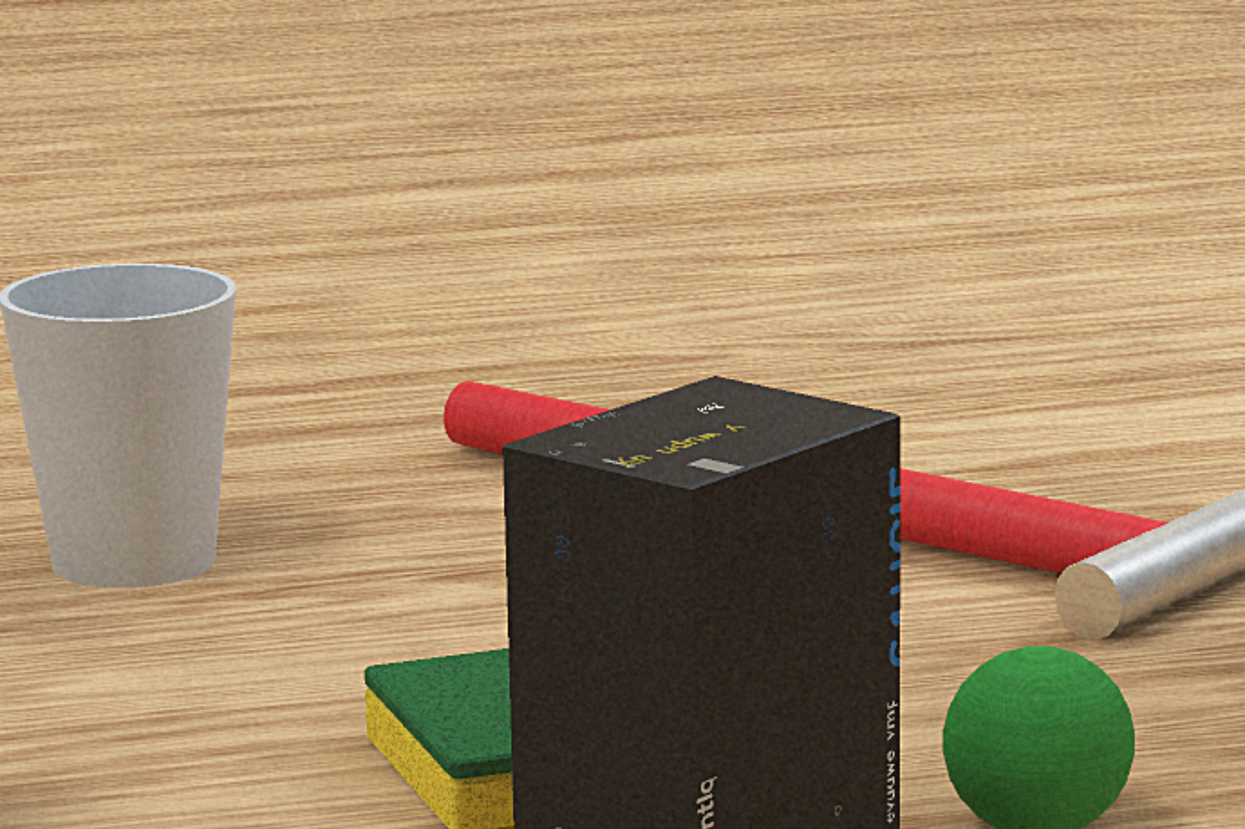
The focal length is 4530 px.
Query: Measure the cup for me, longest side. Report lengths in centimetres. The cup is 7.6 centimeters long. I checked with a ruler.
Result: 7.6 centimeters end to end.
